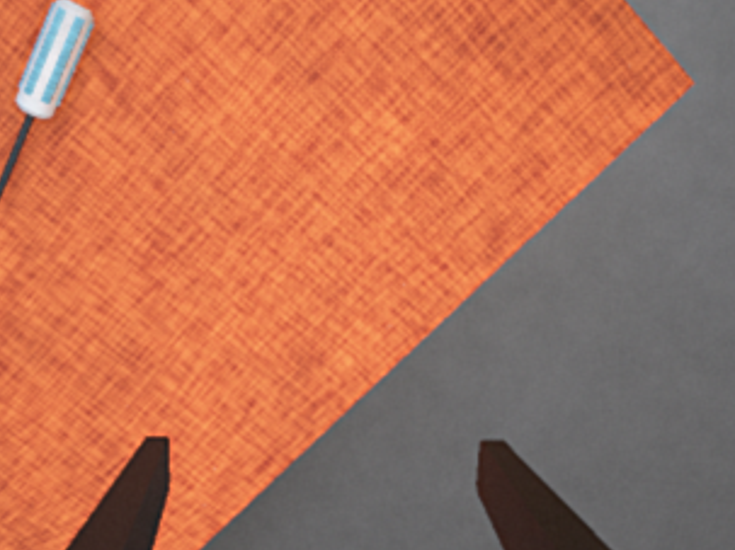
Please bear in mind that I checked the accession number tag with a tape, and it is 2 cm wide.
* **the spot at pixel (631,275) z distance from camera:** 117.5 cm
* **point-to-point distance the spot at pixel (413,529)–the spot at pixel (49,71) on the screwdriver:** 108.2 cm
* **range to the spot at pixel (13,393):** 44.5 cm
